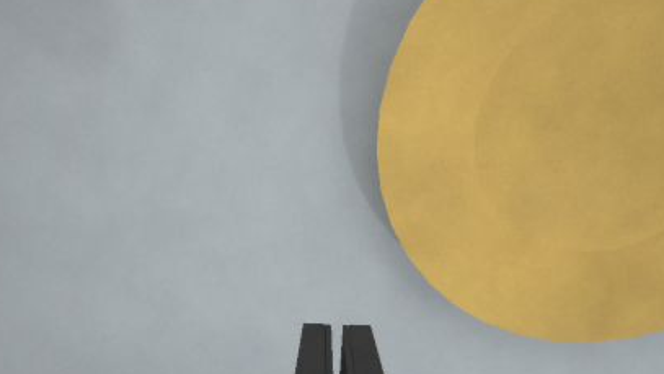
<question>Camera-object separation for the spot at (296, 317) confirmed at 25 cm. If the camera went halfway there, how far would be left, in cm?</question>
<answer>12.5 cm</answer>
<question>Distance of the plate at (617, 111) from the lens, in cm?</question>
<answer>21.2 cm</answer>
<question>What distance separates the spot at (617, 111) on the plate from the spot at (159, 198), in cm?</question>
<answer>20.4 cm</answer>
